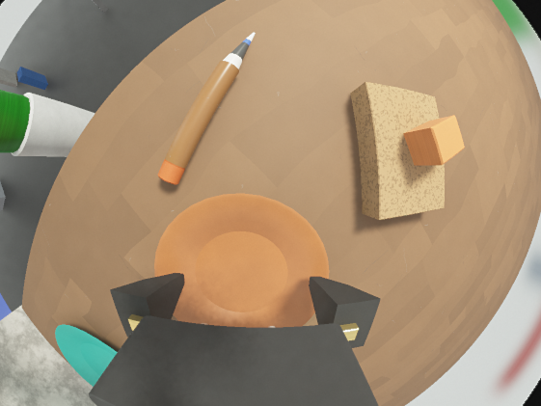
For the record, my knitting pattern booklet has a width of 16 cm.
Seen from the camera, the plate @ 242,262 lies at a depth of 16.9 cm.
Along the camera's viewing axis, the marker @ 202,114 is 13.6 cm out.
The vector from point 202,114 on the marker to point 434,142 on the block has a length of 17.1 cm.
